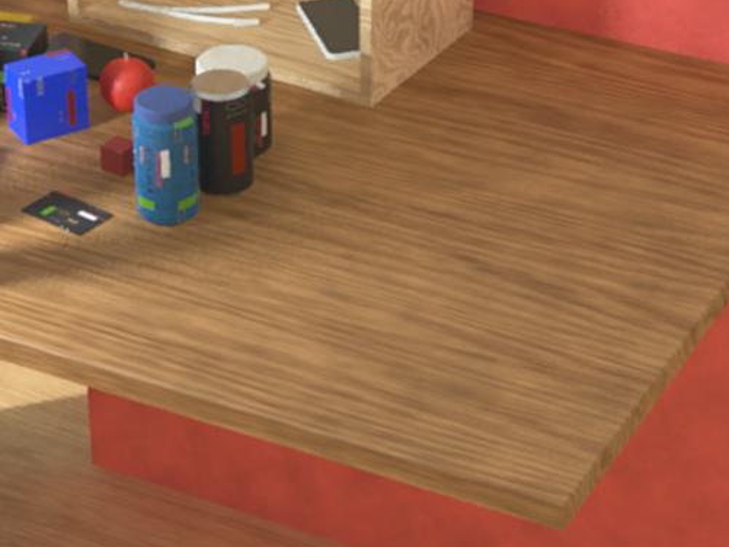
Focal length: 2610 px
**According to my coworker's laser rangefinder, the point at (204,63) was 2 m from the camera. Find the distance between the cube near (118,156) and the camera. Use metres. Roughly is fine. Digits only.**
2

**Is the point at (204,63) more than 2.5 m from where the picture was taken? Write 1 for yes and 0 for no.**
0

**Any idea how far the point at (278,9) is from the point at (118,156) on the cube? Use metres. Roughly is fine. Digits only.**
0.3

